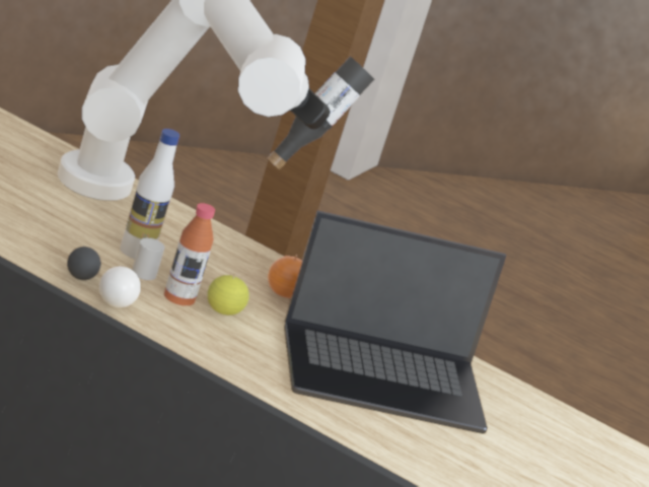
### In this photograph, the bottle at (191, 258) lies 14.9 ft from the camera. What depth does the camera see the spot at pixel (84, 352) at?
~13.4 ft

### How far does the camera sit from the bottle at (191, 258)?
14.9 ft

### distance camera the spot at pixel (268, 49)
~15 ft

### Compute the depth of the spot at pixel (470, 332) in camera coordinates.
~15.3 ft

